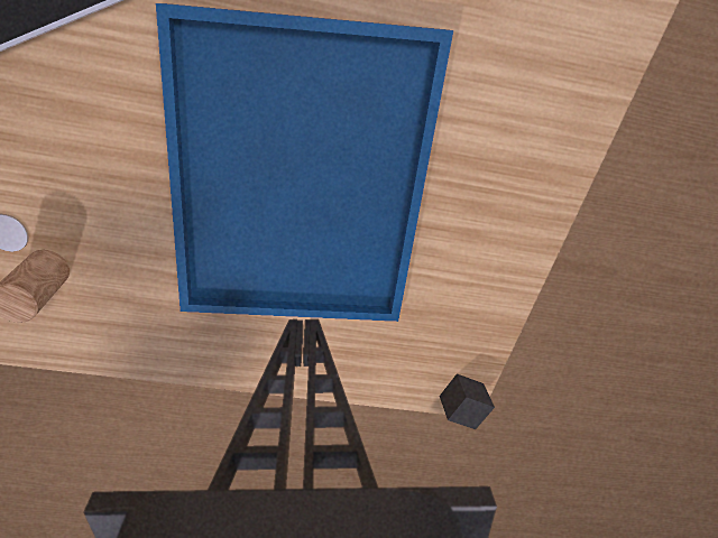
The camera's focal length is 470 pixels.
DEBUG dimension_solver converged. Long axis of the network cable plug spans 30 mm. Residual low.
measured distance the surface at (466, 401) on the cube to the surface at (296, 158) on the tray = 215 mm
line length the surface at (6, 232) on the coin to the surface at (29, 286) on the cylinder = 50 mm
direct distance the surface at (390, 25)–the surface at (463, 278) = 170 mm
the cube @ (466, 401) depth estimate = 358 mm
